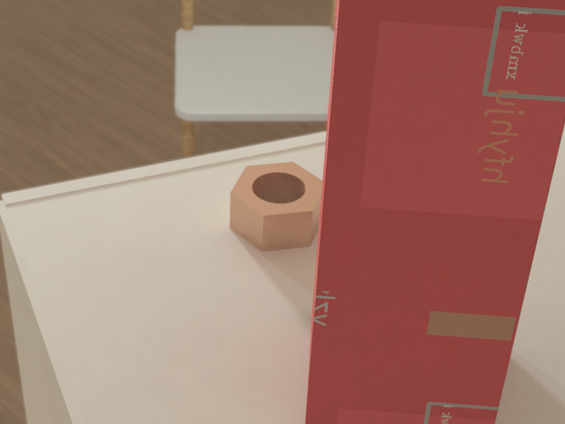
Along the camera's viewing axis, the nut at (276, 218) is 48 cm out.
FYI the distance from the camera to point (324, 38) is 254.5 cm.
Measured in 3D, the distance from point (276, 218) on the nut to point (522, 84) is 17 cm.
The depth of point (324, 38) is 254.5 cm.
